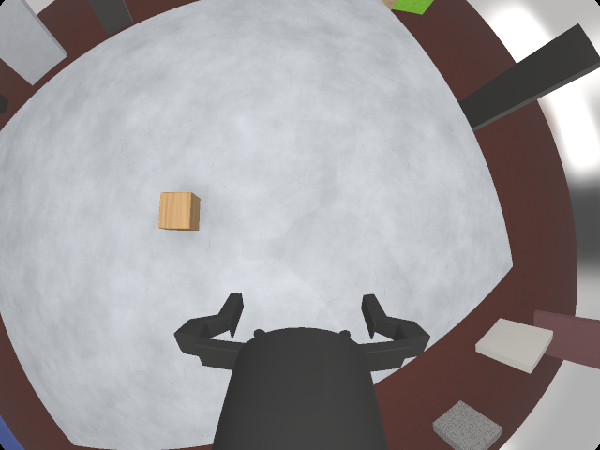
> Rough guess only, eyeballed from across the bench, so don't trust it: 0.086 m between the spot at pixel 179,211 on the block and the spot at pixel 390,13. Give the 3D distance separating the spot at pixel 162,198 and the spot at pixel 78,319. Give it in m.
~0.201 m
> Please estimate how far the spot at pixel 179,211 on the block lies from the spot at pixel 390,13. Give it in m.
~0.483 m
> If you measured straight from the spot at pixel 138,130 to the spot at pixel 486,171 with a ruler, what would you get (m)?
~0.485 m
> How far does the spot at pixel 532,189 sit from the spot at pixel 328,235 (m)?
~2.661 m
